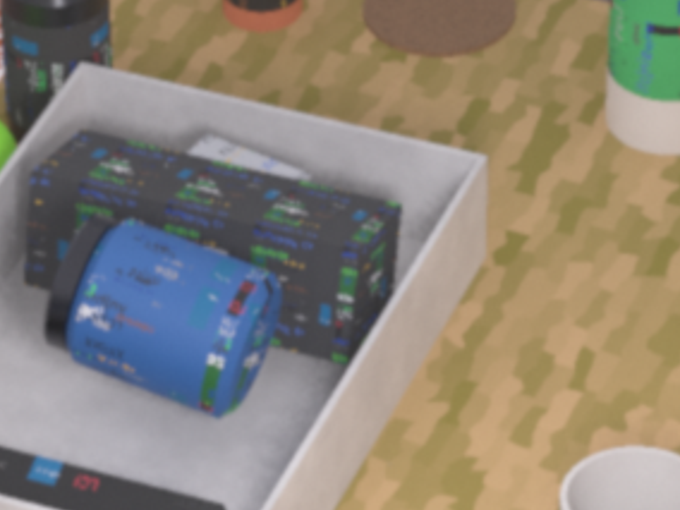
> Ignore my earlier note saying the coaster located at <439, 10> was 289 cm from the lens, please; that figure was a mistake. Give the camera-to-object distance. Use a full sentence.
The camera is separated from the coaster located at <439, 10> by 305 cm.
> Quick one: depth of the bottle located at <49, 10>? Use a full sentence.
Relative to the camera, the bottle located at <49, 10> sits at a depth of 287 cm.
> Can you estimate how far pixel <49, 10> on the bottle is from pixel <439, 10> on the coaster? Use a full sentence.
Going straight from pixel <439, 10> on the coaster to pixel <49, 10> on the bottle covers 29 cm.
